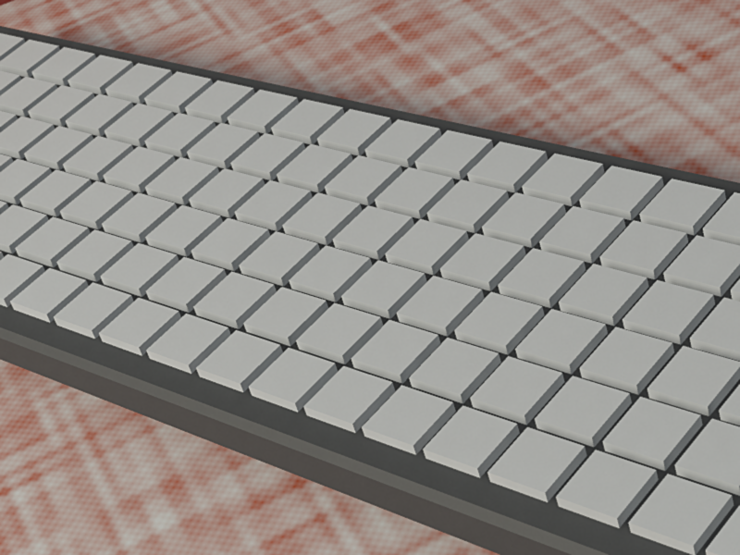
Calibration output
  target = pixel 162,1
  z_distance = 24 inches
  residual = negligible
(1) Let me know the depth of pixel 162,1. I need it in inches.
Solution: 24 inches
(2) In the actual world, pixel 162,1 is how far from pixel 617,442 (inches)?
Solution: roughly 11.7 inches
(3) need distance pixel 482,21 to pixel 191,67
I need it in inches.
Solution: roughly 3.4 inches
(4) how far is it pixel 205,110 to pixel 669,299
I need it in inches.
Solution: roughly 6.6 inches
